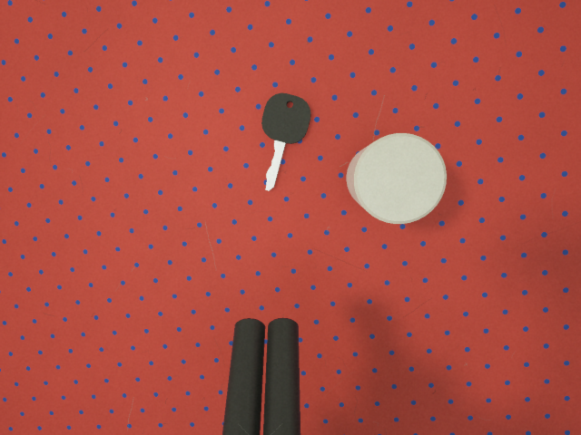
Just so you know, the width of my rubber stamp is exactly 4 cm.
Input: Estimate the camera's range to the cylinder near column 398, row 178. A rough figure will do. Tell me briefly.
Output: Approximately 15 cm.
